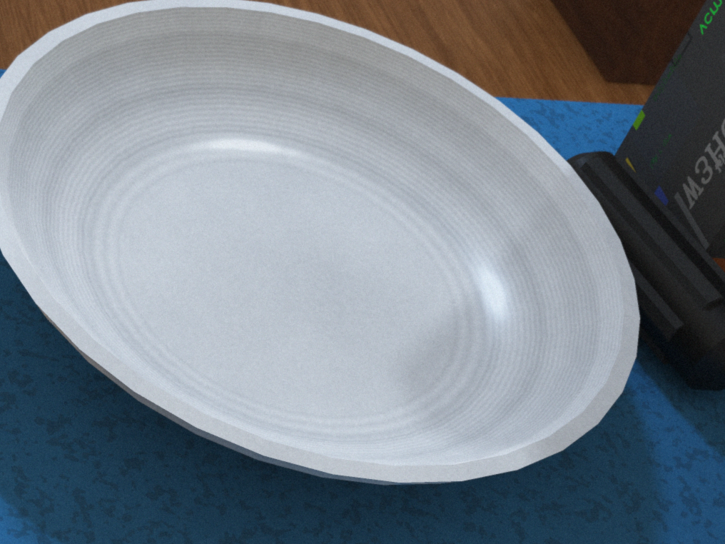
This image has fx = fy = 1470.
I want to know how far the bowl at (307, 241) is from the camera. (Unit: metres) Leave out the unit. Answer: 0.268
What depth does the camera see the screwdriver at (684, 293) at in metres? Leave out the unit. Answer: 0.275
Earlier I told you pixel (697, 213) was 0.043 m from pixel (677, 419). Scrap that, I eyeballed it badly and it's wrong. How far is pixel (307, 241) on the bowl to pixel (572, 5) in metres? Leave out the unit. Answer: 1.565
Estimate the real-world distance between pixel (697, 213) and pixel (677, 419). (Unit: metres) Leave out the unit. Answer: 0.044
